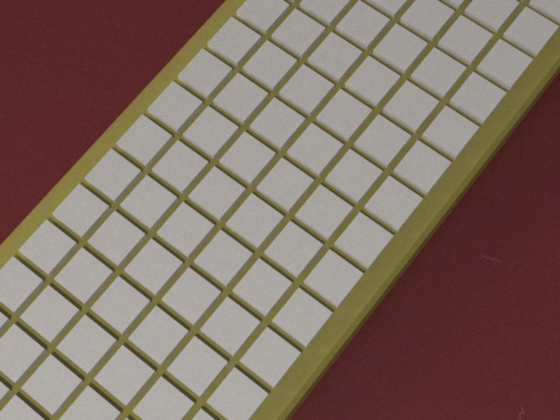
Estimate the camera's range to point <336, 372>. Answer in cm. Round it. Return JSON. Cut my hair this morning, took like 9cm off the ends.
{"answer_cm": 38}

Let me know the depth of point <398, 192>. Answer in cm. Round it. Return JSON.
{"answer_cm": 38}

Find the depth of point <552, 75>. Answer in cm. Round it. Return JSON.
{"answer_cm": 40}

